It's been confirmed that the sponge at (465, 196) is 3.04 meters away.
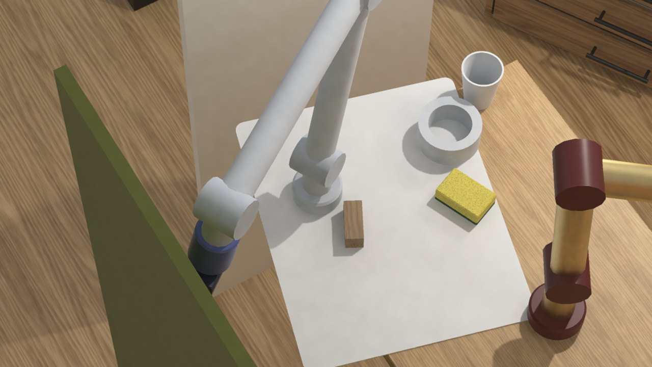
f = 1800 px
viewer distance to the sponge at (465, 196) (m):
3.04
